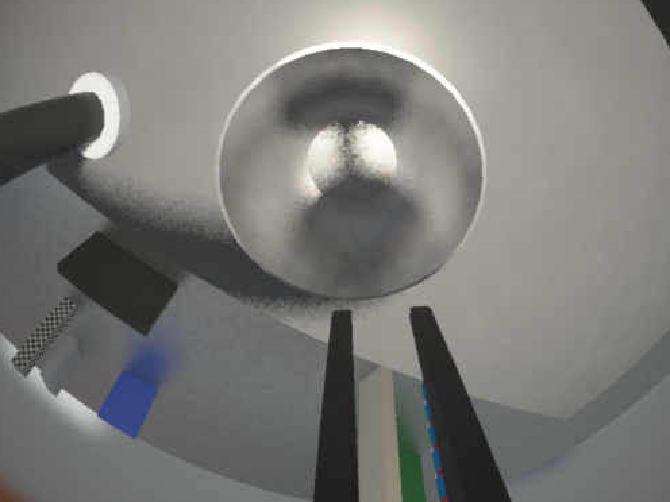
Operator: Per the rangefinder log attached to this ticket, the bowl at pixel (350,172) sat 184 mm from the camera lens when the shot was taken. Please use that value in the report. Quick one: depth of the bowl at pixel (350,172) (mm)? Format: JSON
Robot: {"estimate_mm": 184}
